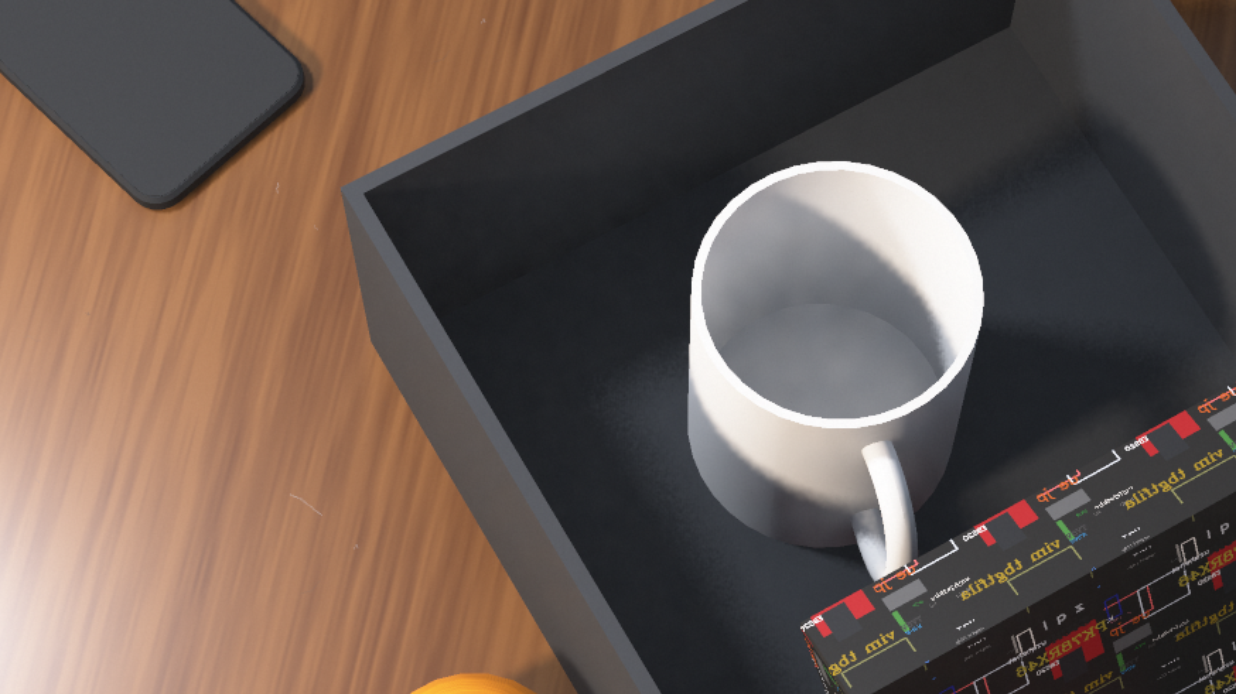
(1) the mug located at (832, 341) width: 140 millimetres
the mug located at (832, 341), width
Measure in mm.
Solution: 140 millimetres wide.
